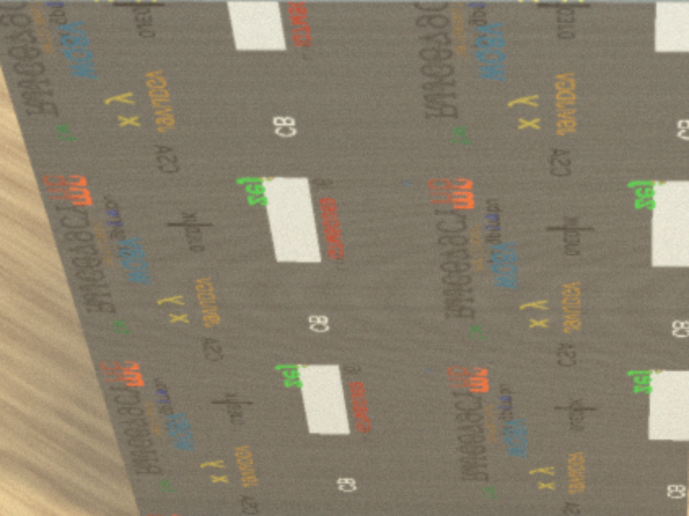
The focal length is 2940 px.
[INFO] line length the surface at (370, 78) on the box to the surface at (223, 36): 2.1cm
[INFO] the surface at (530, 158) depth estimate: 41.5cm
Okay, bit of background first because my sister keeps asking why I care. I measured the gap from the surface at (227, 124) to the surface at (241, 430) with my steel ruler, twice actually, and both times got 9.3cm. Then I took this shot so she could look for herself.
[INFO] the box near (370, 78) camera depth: 39.8cm
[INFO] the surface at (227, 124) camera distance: 41cm
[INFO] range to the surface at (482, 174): 41.7cm
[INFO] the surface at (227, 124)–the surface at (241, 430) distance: 9.3cm
